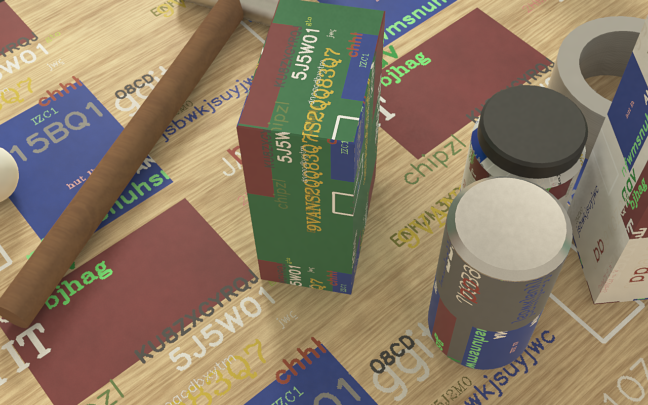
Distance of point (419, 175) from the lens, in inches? 23.8 inches
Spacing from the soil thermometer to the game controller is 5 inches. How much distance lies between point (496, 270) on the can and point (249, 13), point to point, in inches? 13.9 inches
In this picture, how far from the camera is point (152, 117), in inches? 24 inches
